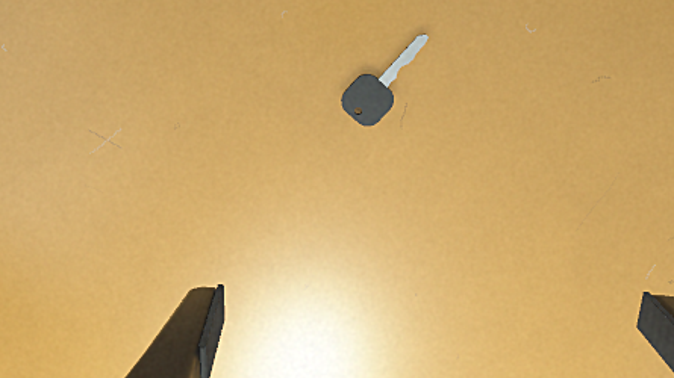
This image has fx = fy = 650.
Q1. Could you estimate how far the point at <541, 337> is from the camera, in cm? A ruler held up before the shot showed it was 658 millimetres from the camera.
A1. 65.8 centimetres.

